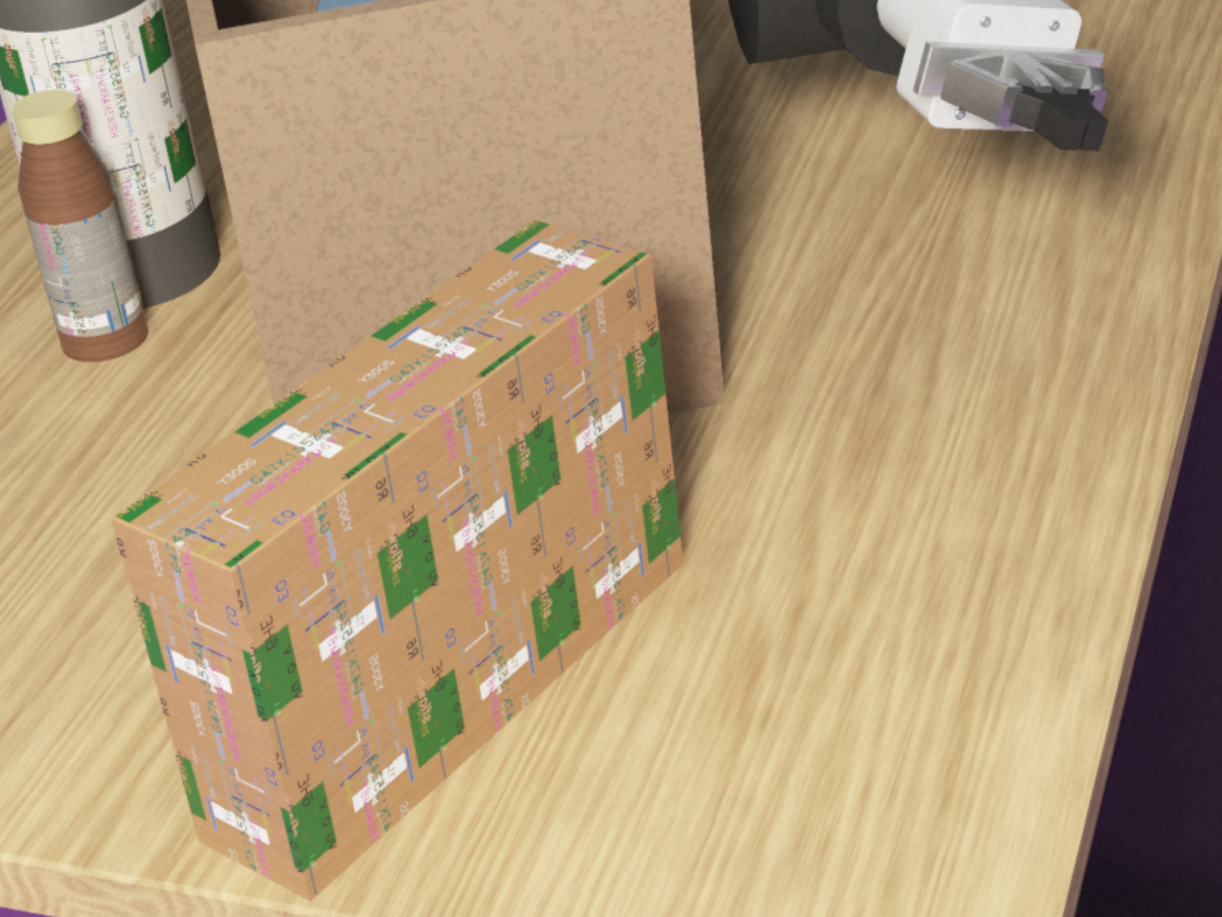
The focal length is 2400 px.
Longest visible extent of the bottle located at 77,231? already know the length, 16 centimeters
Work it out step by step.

Physical span = 16.0 cm (as stated)
There's nothing to calculate: the length is 16.0 cm.
